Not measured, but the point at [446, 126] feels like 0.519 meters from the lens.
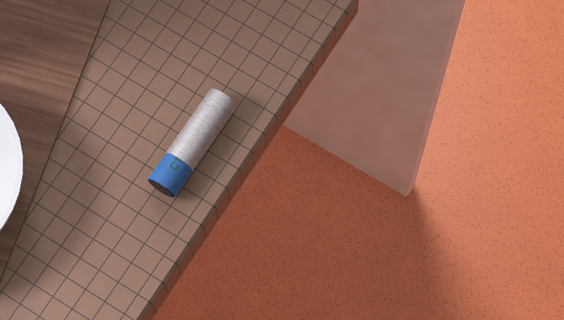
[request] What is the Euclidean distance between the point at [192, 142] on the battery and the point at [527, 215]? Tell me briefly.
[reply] About 0.95 meters, straight-line.
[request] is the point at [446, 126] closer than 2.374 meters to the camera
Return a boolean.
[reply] True
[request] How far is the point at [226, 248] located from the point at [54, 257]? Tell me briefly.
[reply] Just about 0.873 meters.
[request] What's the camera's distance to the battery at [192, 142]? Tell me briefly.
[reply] 0.715 meters.
